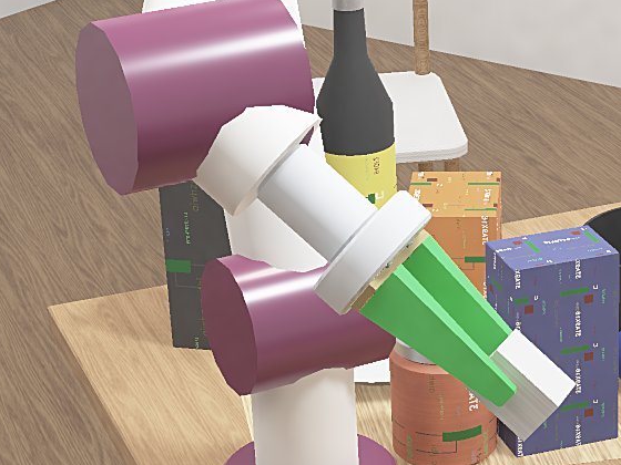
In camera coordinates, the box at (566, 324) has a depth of 1.69 meters.
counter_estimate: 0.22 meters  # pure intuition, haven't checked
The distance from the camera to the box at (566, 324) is 1.69 meters.
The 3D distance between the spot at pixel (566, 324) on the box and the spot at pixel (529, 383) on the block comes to 0.43 meters.
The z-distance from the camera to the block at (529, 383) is 1.27 meters.
